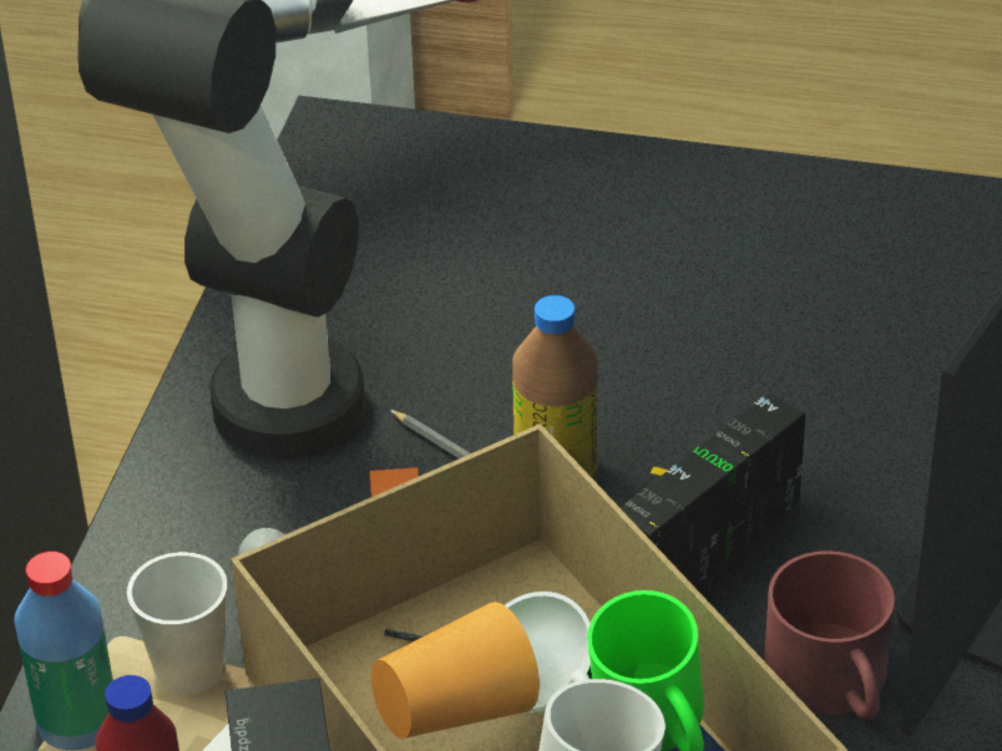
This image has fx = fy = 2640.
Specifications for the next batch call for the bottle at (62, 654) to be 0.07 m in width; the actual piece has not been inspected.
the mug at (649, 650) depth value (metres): 1.84
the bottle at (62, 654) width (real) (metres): 0.06
